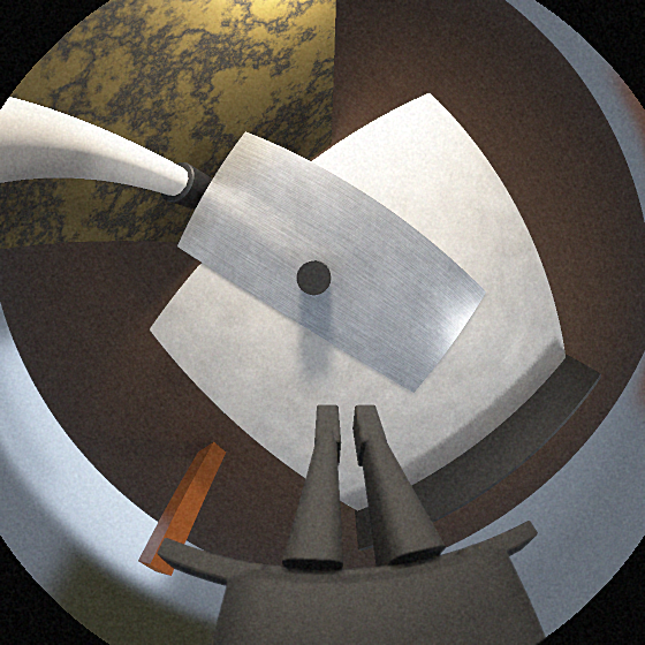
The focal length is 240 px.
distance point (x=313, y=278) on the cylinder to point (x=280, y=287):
10 centimetres.
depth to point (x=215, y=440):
163 centimetres.
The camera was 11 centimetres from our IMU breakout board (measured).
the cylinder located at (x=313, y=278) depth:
37 centimetres.
